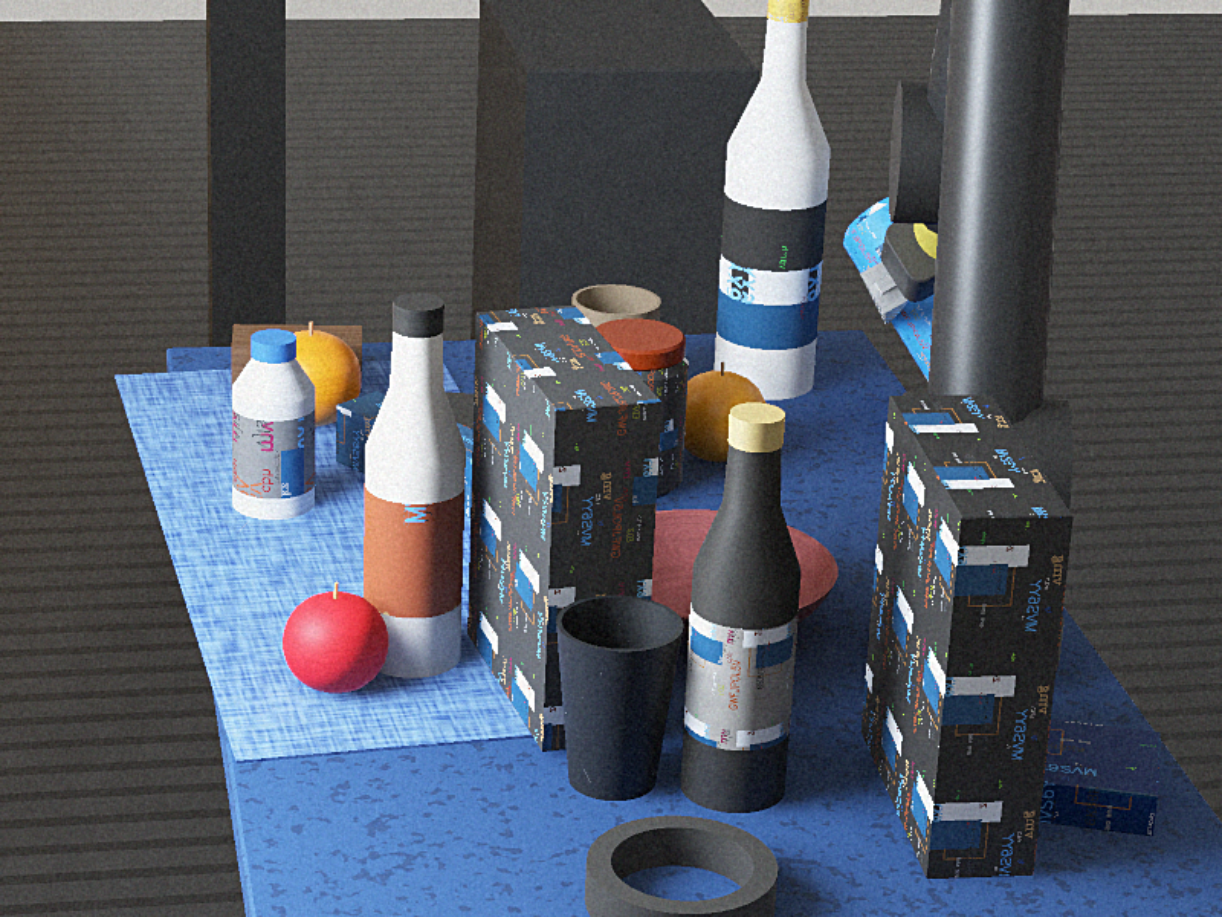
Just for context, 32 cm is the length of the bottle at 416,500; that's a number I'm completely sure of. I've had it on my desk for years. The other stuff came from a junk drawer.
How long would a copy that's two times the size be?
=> 64 cm
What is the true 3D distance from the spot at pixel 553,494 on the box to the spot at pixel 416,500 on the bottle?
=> 17 cm
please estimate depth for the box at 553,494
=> 232 cm
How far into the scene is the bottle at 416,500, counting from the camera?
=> 246 cm
